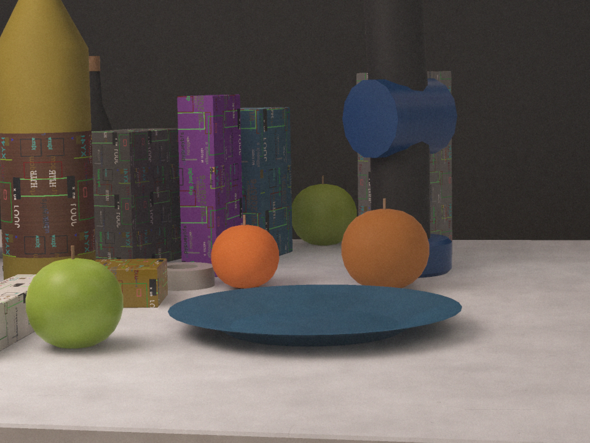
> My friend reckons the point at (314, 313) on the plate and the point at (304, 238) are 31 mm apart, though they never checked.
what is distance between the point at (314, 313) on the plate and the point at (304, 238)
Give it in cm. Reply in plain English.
They're about 47.4 cm apart.
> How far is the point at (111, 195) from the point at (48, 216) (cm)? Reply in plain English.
20.9 cm or so.
